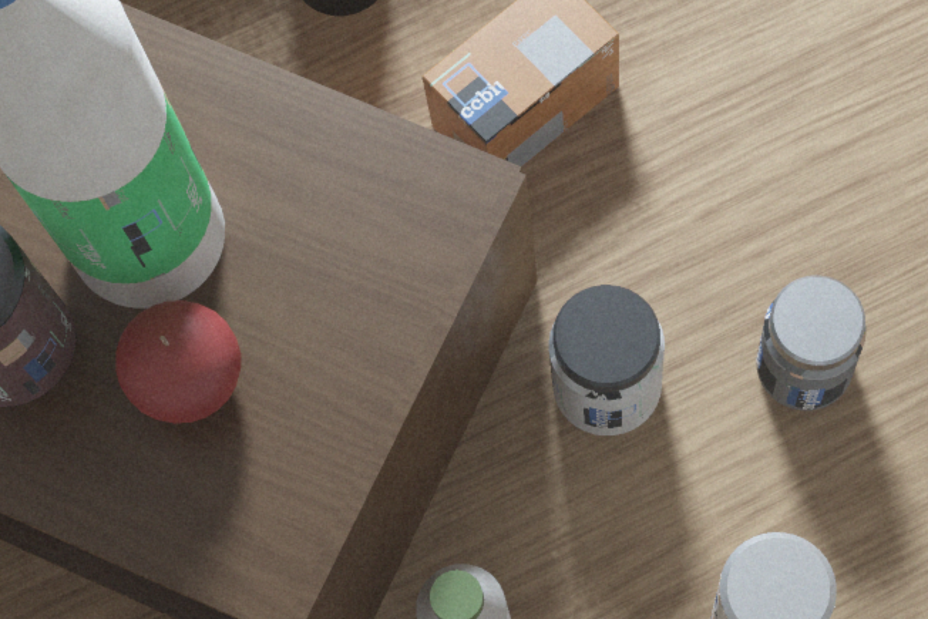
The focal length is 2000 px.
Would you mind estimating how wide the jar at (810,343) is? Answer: 2.4 inches
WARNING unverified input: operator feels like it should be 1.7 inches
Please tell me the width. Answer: 2.4 inches
